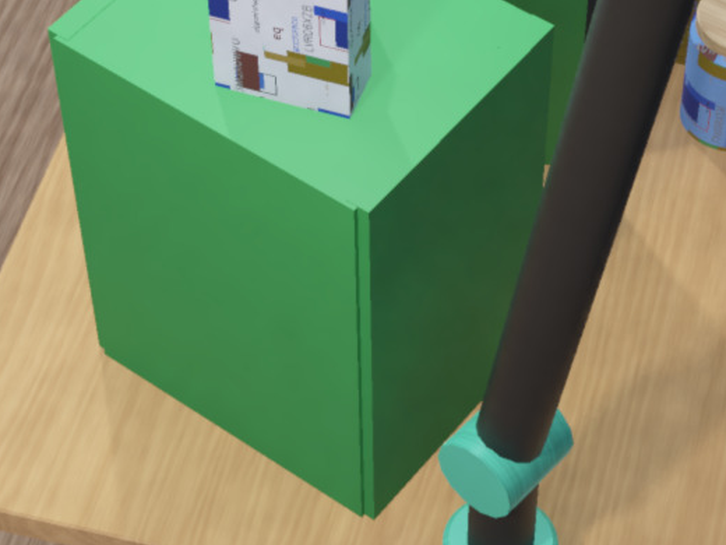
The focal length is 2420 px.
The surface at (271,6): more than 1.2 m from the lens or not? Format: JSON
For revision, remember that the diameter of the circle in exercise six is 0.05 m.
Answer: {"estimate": true}
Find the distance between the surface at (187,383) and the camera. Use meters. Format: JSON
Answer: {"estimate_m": 1.76}
